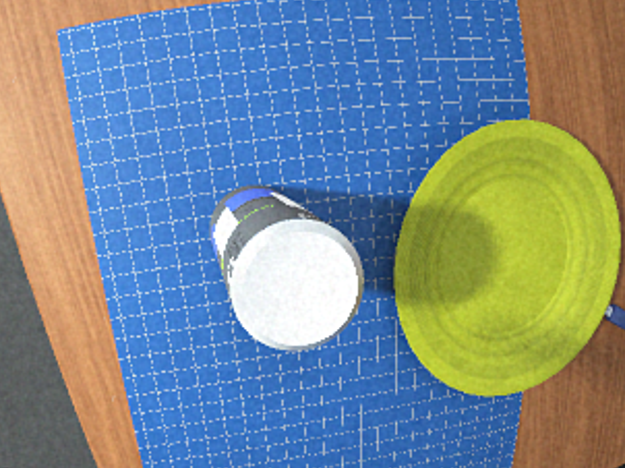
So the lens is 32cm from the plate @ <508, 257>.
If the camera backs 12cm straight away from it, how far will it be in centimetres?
44cm
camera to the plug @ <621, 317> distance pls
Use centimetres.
about 35cm
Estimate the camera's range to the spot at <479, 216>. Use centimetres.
about 31cm
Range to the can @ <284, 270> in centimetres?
about 17.4cm
